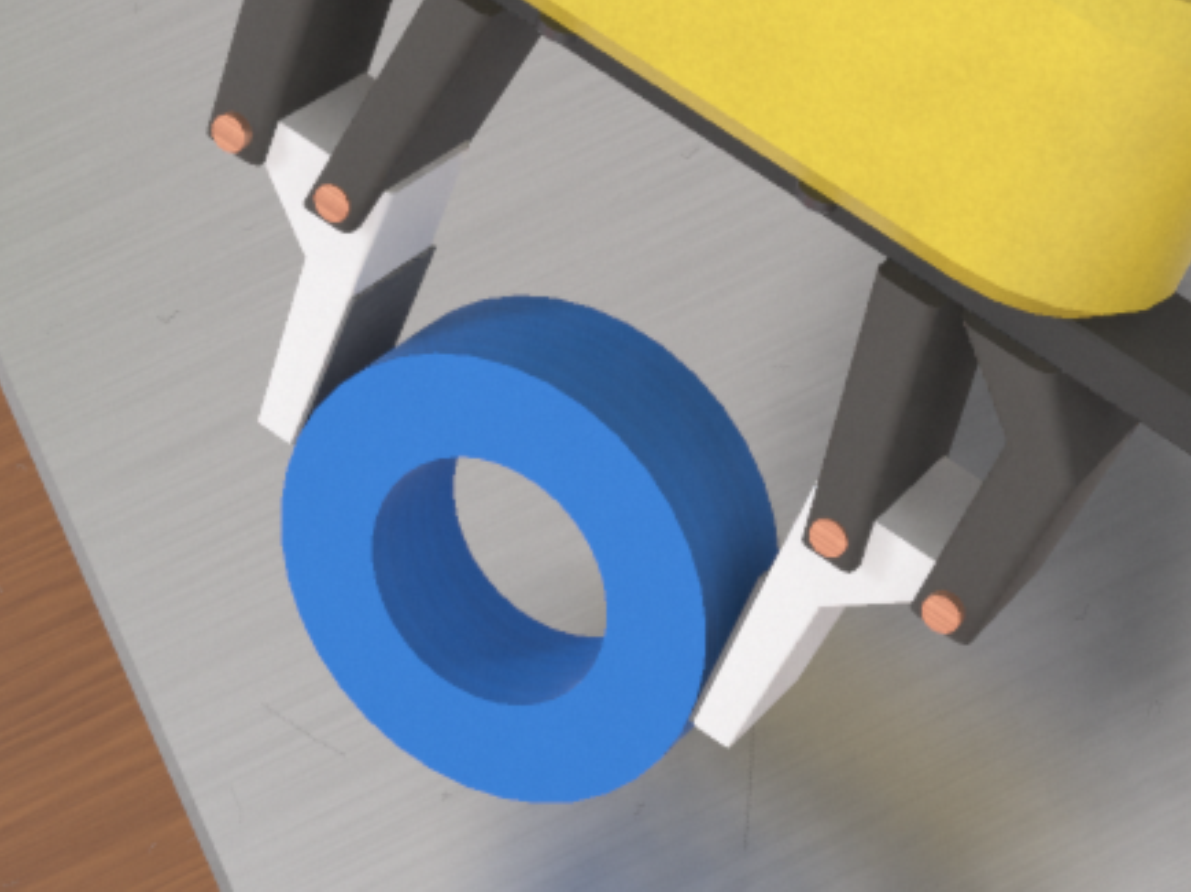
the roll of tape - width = 2 inches
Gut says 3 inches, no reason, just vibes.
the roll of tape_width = 2 inches
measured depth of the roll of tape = 18 inches
